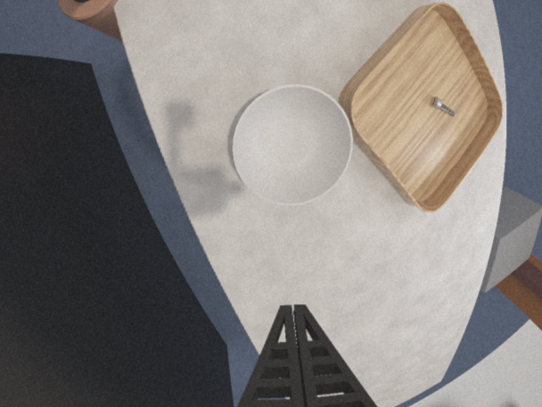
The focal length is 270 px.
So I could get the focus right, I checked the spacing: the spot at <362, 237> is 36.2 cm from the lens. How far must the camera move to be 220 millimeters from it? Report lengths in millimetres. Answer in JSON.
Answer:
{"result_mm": 142}
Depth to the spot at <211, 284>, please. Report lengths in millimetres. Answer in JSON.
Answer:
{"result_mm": 1063}
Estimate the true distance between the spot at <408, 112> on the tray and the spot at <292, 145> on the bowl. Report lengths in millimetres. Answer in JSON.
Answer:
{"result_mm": 158}
